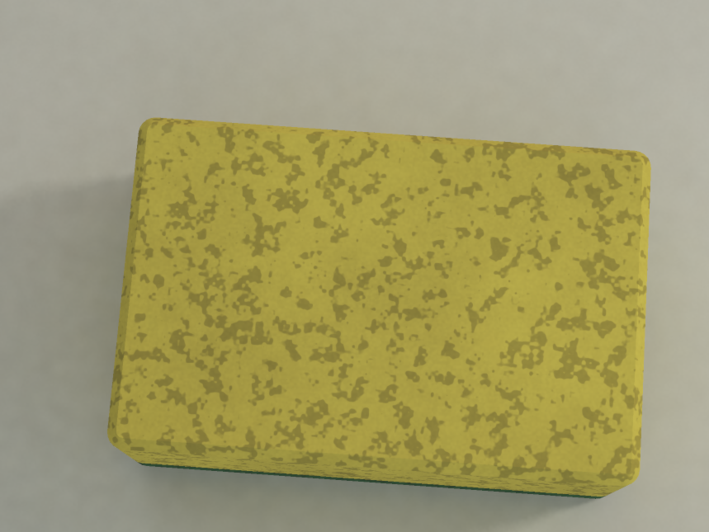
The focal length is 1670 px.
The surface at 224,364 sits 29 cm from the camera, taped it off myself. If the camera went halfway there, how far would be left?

That would be 14.5 cm.

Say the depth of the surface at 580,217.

The depth of the surface at 580,217 is 29.5 cm.

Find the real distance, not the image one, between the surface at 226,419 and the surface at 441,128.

As the crow flies, the surface at 226,419 to the surface at 441,128 is 8.2 cm.

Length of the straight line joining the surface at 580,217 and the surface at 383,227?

Taking depth into account, the surface at 580,217 and the surface at 383,227 are 3.5 cm apart.

